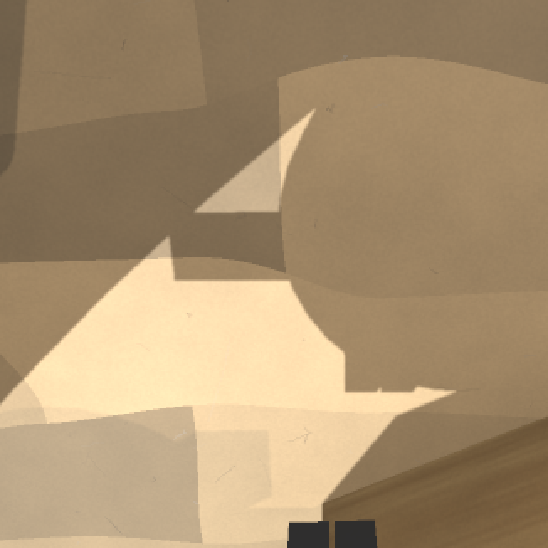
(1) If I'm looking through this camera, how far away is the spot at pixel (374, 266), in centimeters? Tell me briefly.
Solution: Roughly 15 centimeters.
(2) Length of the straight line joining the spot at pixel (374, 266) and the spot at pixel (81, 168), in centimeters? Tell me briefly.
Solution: Roughly 6.6 centimeters in a straight line.
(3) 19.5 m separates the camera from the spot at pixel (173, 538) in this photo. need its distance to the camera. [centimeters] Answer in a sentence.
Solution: It looks closer to 19.5 centimeters, so I'd double-check that 19.5 m.
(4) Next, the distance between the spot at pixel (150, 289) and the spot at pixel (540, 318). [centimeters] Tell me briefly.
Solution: About 9 centimeters apart.
